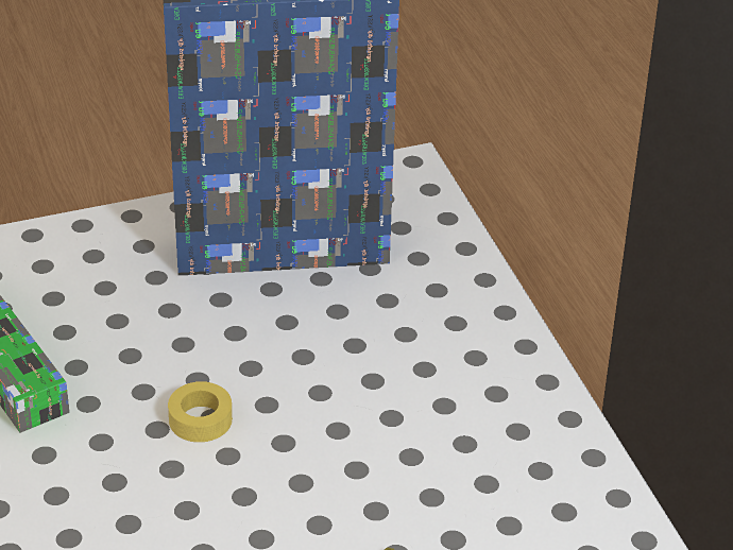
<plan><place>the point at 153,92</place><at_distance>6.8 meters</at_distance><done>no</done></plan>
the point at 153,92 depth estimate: 3.1 meters.
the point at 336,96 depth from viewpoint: 1.6 meters.
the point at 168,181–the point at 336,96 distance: 1.3 meters.
